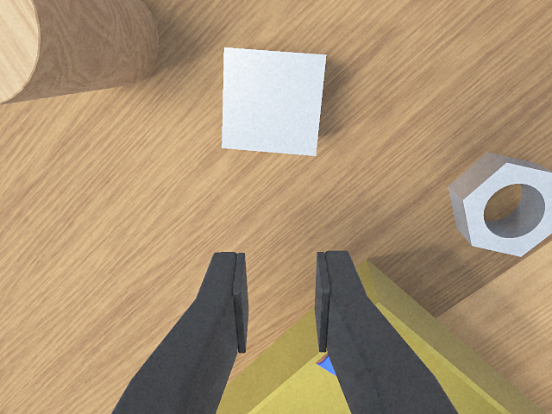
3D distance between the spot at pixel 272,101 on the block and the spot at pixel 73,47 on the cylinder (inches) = 2.6
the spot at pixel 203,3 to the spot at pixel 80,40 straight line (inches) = 2.8
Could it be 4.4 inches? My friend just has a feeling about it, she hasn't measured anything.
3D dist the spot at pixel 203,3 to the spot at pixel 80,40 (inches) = 2.8
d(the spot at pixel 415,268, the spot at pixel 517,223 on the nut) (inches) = 2
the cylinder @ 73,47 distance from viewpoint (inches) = 4.6
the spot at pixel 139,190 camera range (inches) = 8.2
